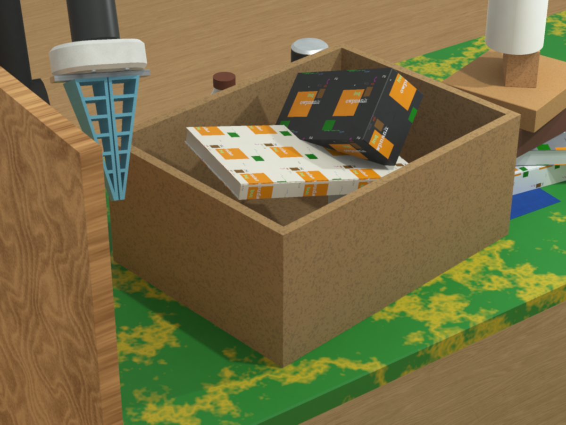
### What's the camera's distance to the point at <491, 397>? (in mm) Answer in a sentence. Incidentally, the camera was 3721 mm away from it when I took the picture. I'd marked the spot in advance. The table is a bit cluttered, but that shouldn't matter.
No need to estimate: it's 3721 mm.

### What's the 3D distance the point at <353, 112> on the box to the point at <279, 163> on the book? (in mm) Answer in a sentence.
I get 150 mm.

